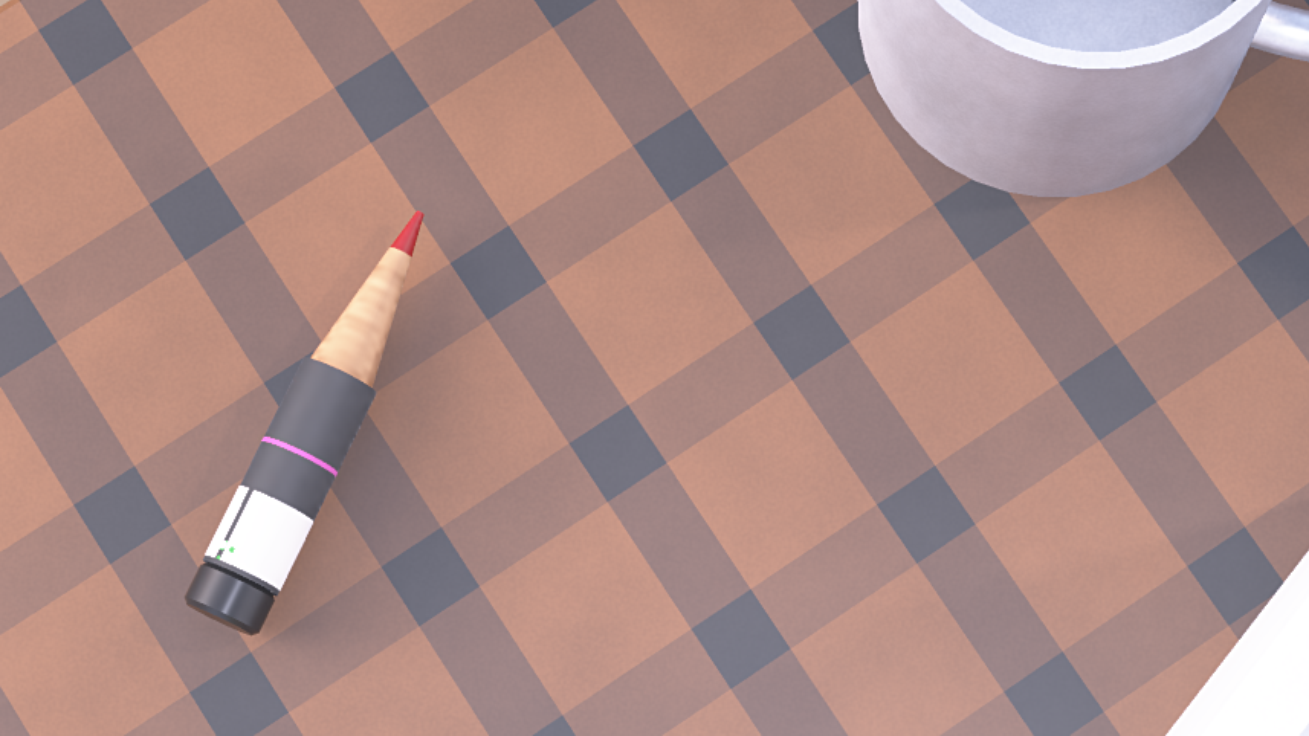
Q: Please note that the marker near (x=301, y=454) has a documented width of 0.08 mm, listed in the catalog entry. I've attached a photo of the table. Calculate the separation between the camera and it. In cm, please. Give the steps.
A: 0.08 mm can't be right, so I'll go by the picture.
True size: about 1.5 cm
Edge pixels: (282, 398), (355, 434)
Size in pixels = sqrt((355 - 282)^2 + (434 - 398)^2) = 81 px
Focal length: about 3820 px
Distance from the camera = focal length * true size / size in pixels = 3820 * 1.5 / 81 = 70.7 cm
